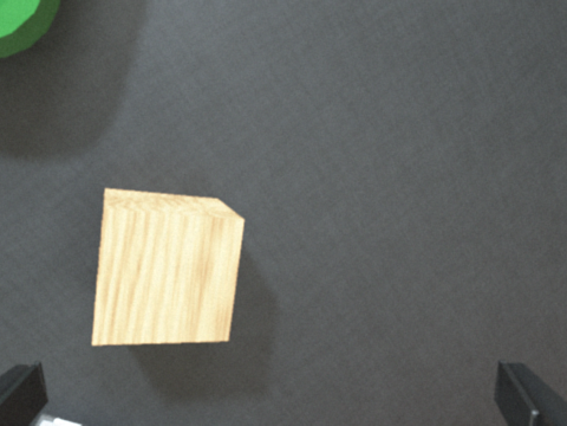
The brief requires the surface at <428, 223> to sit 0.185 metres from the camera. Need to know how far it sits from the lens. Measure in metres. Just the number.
0.253
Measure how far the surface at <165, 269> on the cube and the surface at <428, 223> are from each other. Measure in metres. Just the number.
0.148
